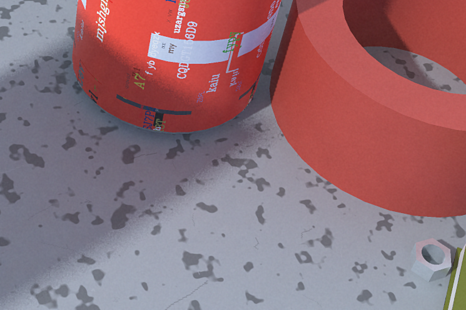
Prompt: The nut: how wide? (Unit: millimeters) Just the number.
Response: 14

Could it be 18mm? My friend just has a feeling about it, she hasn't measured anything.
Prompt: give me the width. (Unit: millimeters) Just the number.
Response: 14

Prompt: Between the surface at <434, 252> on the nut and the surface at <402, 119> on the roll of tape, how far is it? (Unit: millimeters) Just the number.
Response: 53

